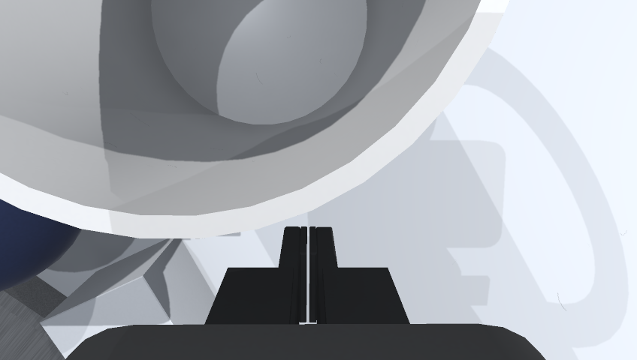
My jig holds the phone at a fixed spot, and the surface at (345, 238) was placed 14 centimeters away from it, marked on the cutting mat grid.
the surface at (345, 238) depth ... 14 centimeters
